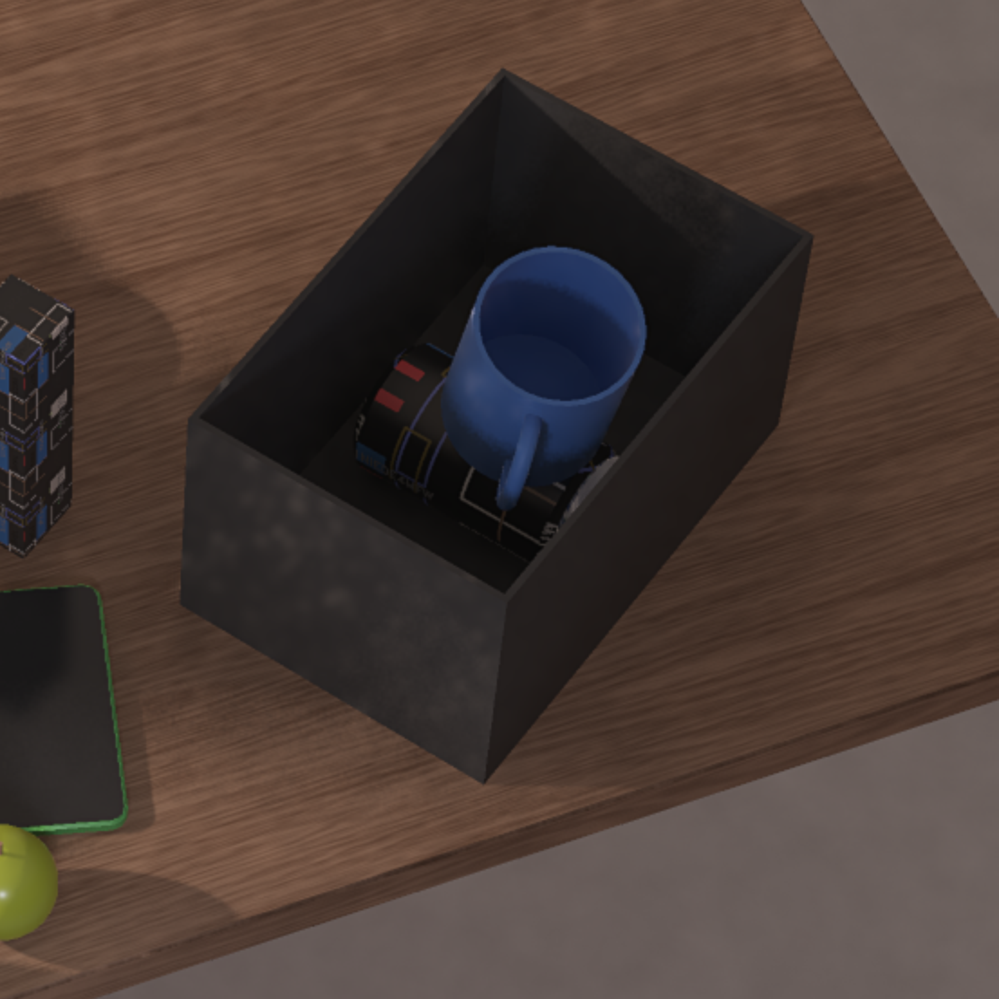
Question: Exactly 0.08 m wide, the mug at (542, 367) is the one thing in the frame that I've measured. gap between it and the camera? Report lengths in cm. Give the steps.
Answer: Actual size ≈ 8.0 cm (your figure)
Opposite edges: (460, 341), (614, 413)
Apparent size = √((614 - 460)² + (413 - 341)²) = 170 px
Focal length ≈ 5560 px
Distance = focal length × actual size / apparent size = 5560 × 8.0 / 170 = 261.6 cm
